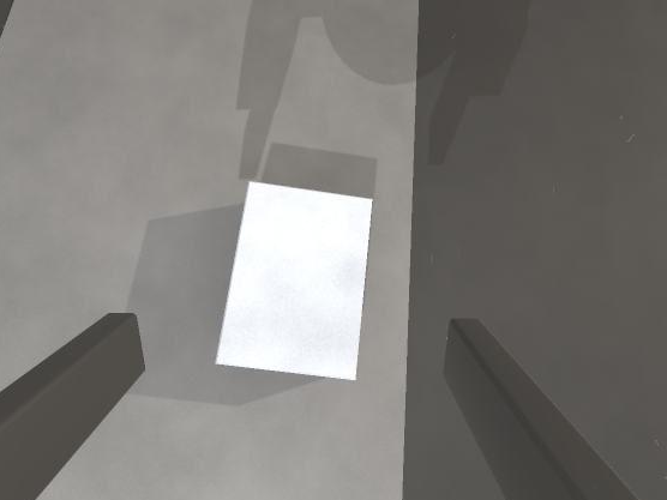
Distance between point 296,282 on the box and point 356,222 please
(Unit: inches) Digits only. 1.6
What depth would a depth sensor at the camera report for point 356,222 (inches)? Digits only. 6.3
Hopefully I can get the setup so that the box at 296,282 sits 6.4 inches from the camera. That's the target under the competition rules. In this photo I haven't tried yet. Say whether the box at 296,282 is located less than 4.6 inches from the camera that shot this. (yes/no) no
